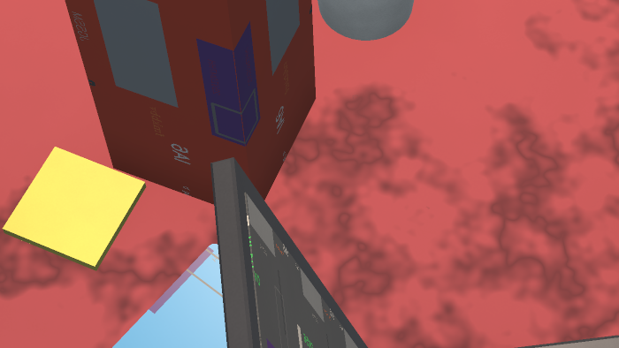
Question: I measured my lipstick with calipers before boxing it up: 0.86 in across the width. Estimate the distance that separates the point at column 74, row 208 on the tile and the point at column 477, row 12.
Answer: 8.9 in

